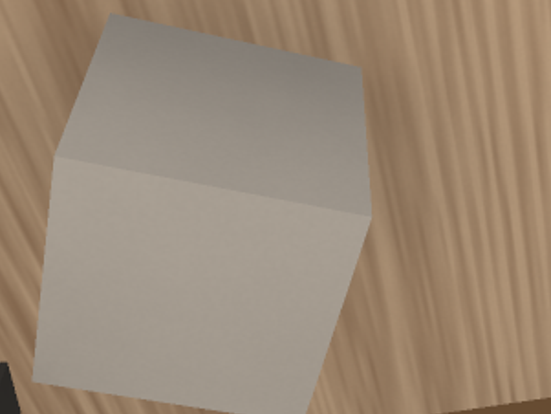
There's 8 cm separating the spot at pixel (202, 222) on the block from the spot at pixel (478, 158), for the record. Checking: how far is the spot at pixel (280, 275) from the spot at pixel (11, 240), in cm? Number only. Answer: 9.1
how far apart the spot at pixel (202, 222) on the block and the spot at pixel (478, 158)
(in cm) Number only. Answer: 8
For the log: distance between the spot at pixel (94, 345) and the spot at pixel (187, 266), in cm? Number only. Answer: 2.7
